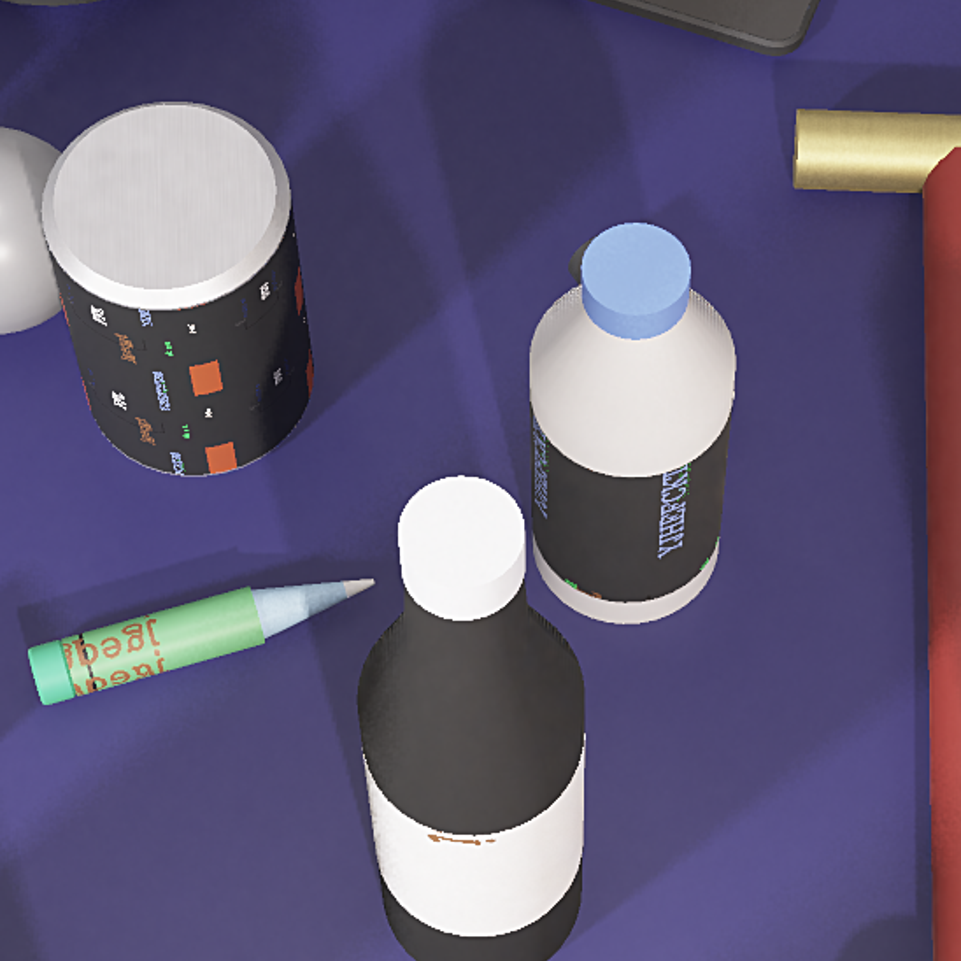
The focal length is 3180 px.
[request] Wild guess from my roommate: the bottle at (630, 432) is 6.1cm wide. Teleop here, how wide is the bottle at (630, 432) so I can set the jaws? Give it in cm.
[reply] 5.8cm
